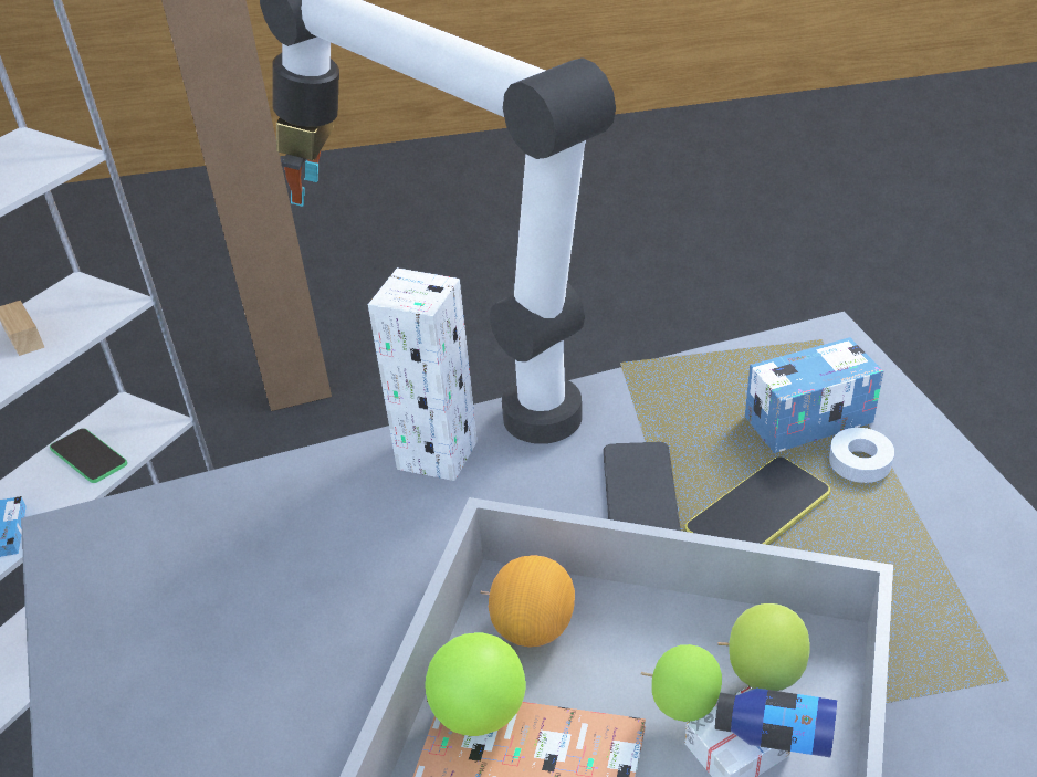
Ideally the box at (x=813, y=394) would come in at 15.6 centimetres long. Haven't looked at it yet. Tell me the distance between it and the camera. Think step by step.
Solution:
True size ≈ 15.7 cm
Endpoints: (745, 413), (883, 374)
Size in the image = sqrt((883 - 745)^2 + (413 - 374)^2) = 143 px
Focal length ≈ 1130 px
Depth = focal length * true size / size in the image = 1130 * 15.7 / 143 = 124.1 cm
